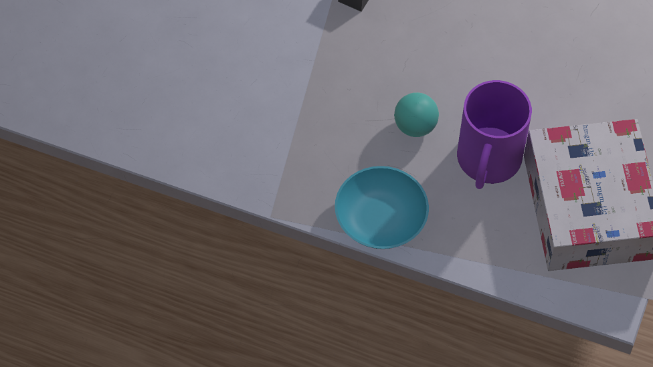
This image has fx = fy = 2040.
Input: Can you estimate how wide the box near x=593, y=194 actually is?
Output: 0.15 m
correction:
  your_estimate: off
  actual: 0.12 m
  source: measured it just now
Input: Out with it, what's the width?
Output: 0.12 m
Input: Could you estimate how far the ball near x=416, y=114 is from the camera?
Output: 2.1 m
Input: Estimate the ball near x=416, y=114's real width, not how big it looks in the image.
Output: 0.04 m
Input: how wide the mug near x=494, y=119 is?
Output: 0.07 m
